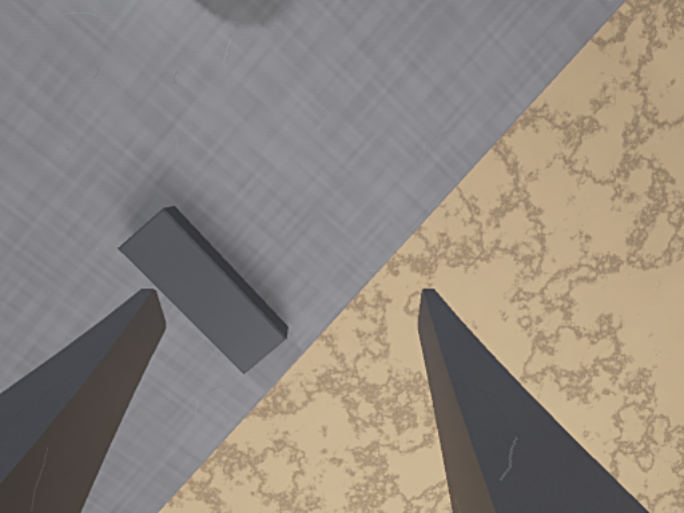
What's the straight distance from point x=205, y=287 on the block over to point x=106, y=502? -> Close to 6.4 inches.
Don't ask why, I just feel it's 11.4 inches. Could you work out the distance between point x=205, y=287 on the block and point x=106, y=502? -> It's about 6.4 inches.
